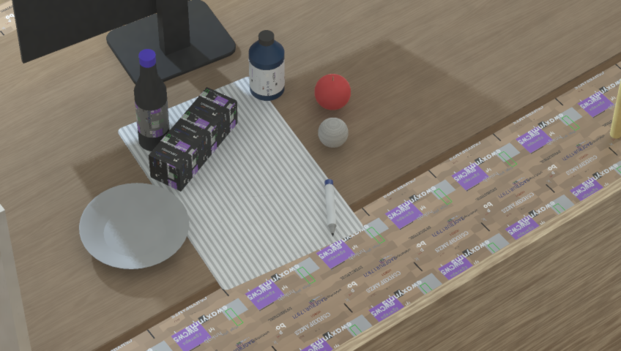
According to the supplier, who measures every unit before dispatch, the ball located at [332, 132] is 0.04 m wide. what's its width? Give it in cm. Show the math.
Physical span ≈ 4.0 cm (from the question)
No estimate is needed, so the answer is 4.0 cm.
